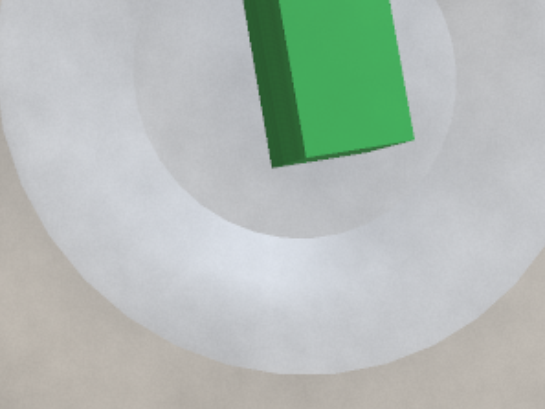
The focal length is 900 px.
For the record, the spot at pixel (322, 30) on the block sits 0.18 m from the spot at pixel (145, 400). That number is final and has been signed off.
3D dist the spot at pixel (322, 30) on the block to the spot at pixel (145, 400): 0.18 m
